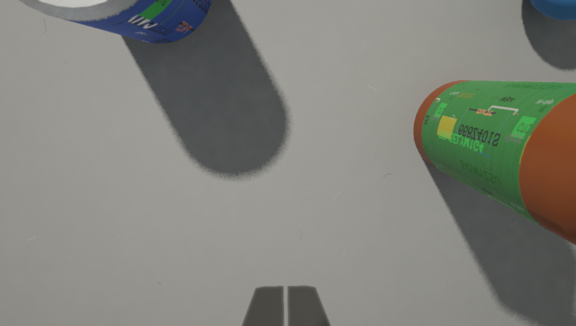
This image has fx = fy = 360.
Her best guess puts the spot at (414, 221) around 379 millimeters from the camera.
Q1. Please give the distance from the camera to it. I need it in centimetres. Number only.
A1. 27.9

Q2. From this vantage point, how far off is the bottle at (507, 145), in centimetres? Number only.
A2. 15.9

